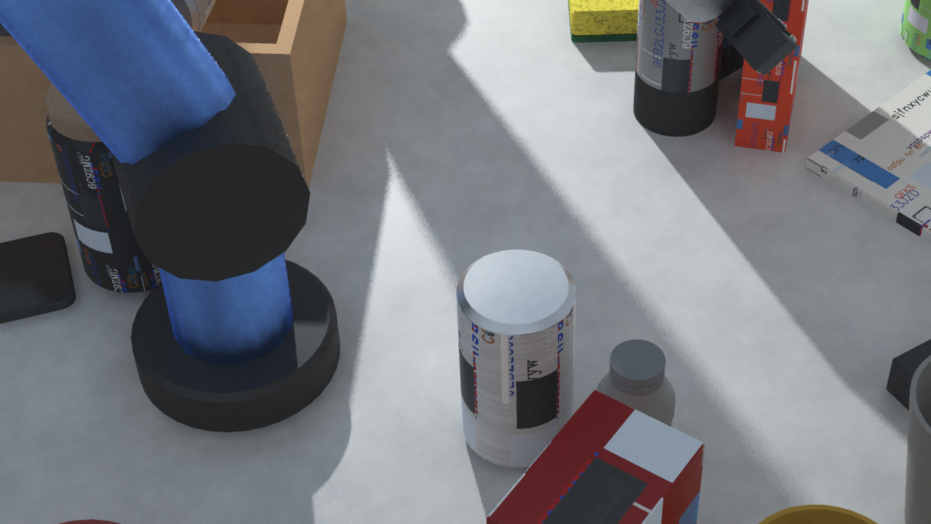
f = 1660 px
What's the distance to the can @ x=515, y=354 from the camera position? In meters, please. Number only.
0.903
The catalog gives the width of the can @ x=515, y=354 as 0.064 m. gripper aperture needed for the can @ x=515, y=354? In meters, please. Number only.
0.064
